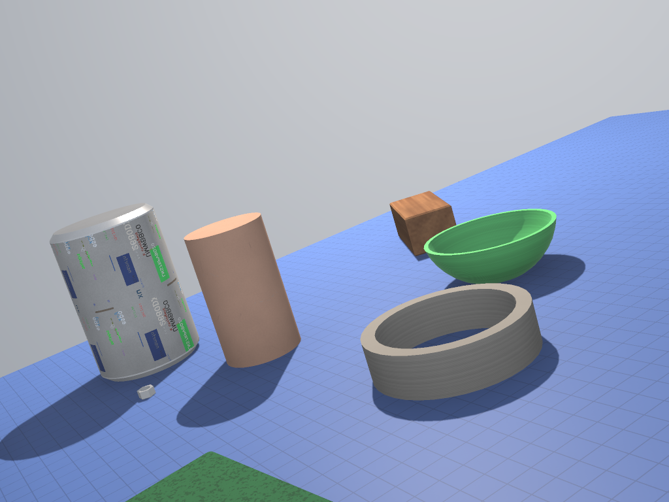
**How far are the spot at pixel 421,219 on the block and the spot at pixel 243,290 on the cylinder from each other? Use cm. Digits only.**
19.8

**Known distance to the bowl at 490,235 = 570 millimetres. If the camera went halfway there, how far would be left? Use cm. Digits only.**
28.5

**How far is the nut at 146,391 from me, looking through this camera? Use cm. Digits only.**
50.5

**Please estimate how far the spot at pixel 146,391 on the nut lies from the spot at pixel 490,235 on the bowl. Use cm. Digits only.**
25.8

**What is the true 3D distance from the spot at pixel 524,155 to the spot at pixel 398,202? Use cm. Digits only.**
28.1

